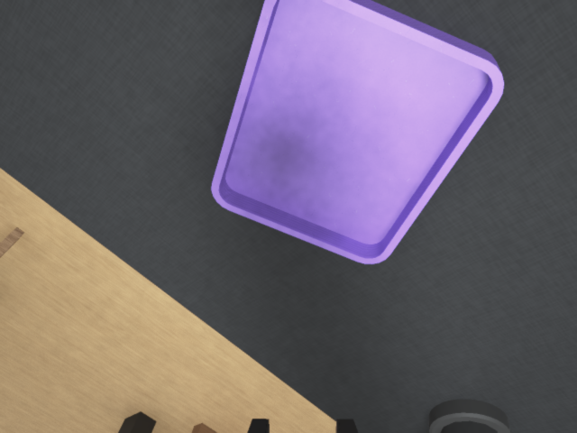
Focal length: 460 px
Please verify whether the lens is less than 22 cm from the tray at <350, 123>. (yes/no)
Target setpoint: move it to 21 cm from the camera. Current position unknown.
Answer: no
